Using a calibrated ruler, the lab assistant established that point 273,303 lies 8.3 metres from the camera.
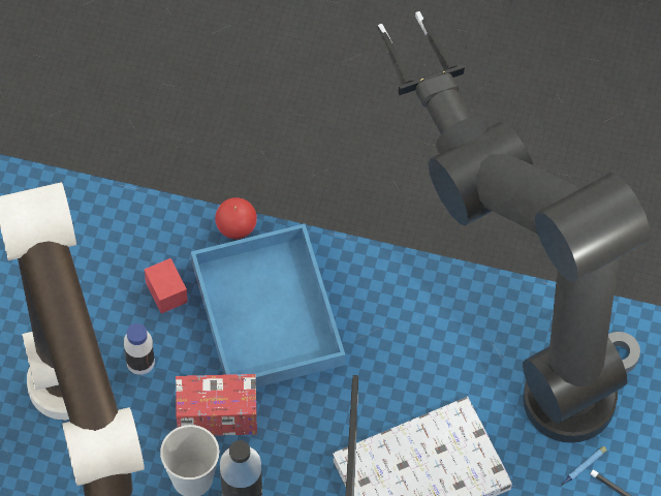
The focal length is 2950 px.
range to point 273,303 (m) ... 8.3
